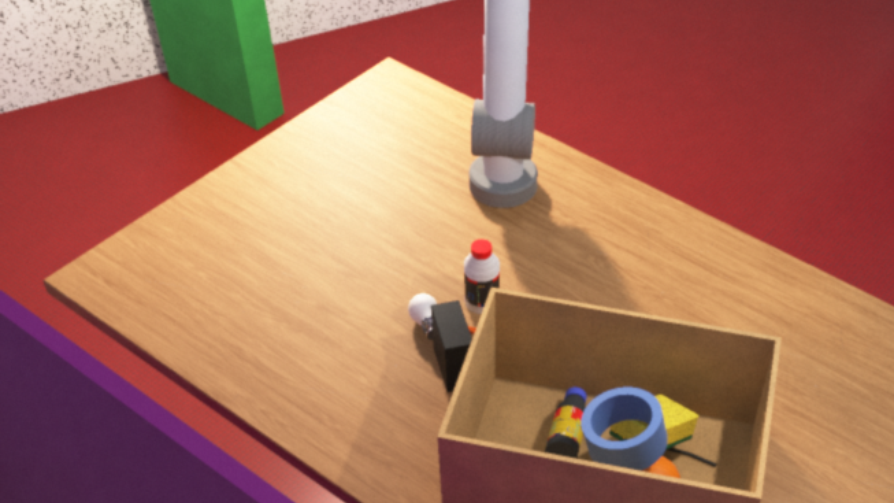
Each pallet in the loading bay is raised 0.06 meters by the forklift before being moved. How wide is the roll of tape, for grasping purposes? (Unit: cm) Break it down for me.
Depth ≈ 140.4 cm
Edge pixels: (584, 439), (663, 421)
Apparent span = √((663 - 584)² + (439 - 421)²) = 81 px
Focal length ≈ 1170 px
Physical span = depth × apparent span / focal length = 140.4 × 81 / 1170 = 9.7 cm
